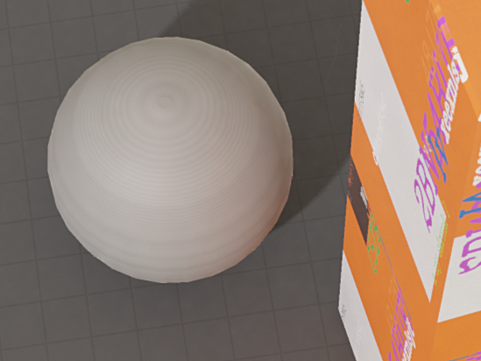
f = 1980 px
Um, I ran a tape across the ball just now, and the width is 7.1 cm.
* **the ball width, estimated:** 7.1 cm
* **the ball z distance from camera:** 55.5 cm
